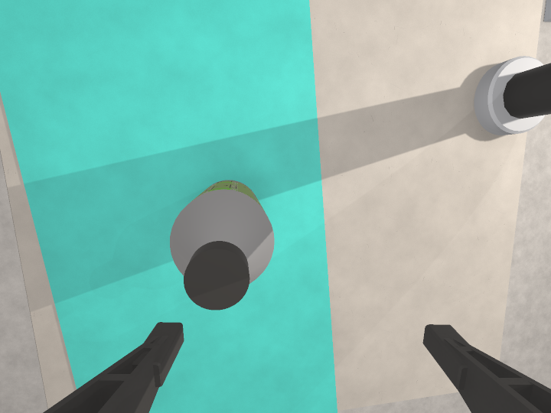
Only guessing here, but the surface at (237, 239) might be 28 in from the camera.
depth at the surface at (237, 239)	5.8 in
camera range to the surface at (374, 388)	15.2 in
